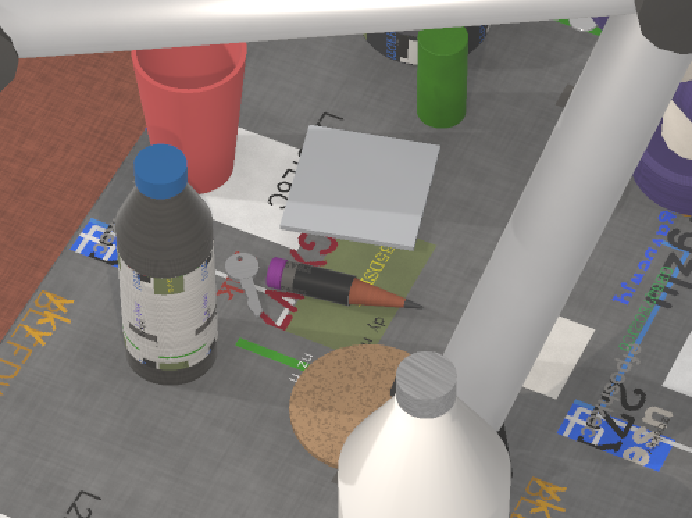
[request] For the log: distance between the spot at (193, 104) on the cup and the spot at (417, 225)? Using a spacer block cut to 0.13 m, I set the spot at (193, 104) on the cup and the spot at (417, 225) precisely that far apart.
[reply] 0.13 m
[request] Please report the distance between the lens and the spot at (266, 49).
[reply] about 1.98 m
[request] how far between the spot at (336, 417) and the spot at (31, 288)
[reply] about 0.91 m
